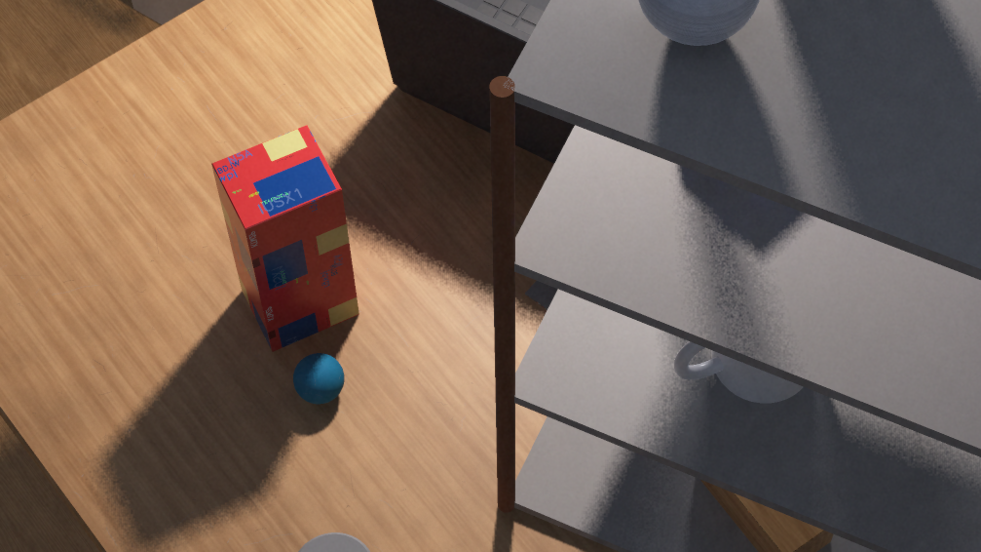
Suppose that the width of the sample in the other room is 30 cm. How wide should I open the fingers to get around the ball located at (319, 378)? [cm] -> ~4 cm.
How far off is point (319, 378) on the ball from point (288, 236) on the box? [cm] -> ~14 cm.
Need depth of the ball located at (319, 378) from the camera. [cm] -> ~159 cm.
